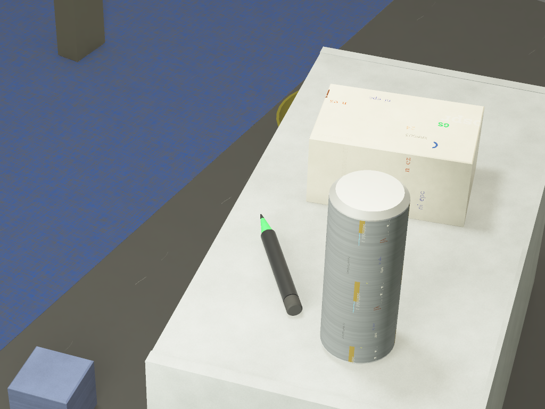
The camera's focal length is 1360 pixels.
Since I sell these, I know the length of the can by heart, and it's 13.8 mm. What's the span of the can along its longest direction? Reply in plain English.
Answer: About 13.8cm, going by the photo. Is 13.8 mm a typo?
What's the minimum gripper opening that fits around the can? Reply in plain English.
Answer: I'd say 5.2cm.
